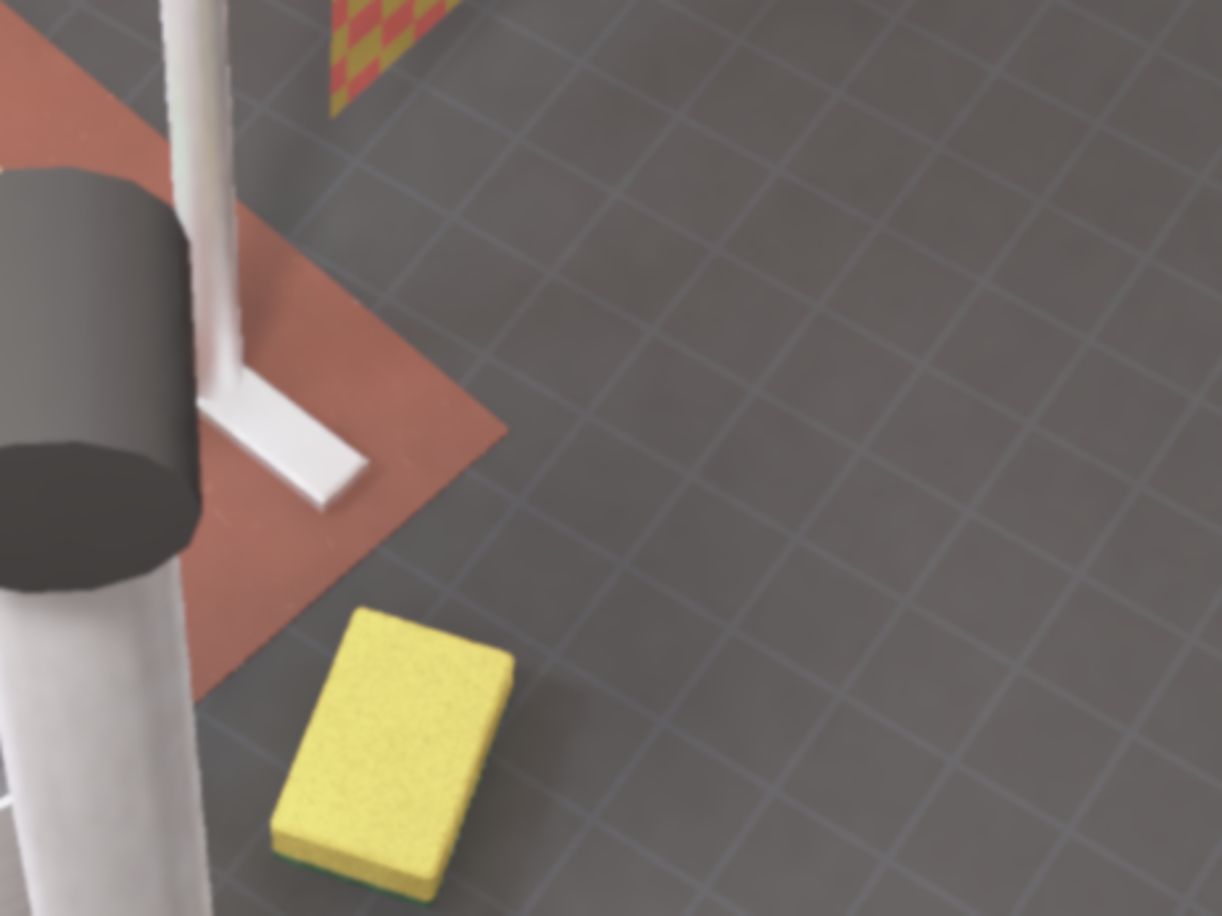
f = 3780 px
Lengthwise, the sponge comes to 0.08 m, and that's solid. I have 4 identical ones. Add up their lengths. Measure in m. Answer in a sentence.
That comes to 0.32 metres.

